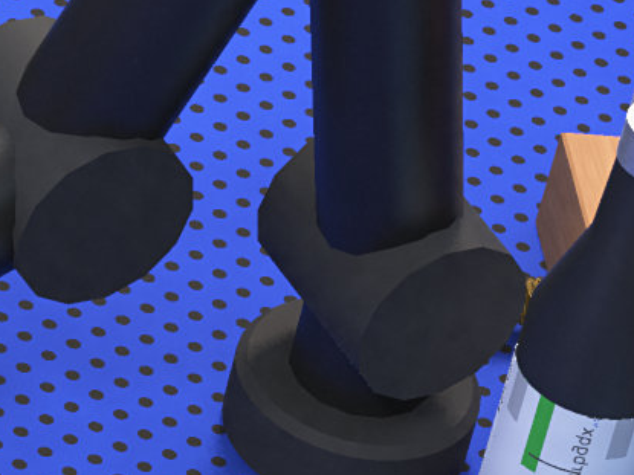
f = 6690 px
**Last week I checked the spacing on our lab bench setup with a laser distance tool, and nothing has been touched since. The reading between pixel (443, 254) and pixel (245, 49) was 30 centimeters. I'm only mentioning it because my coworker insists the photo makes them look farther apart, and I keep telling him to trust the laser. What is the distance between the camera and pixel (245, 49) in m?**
2.68 m

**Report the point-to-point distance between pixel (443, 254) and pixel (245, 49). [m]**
0.3 m

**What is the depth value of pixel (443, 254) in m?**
2.4 m

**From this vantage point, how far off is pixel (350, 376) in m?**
2.45 m

